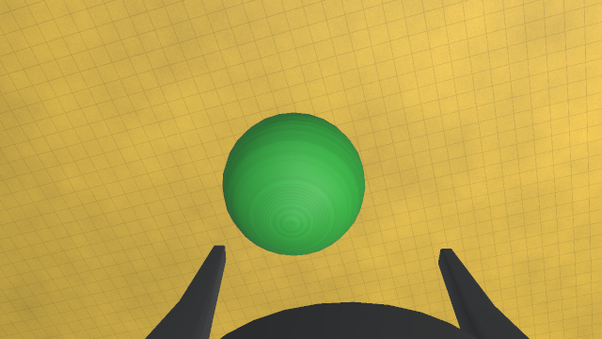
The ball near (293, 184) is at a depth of 20.6 cm.
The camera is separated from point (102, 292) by 31.8 cm.
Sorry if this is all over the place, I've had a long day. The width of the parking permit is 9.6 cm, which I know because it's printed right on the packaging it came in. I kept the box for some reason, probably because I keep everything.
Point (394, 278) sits 30.8 cm from the camera.
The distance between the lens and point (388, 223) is 28.9 cm.
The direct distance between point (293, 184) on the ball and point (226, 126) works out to 7.3 cm.
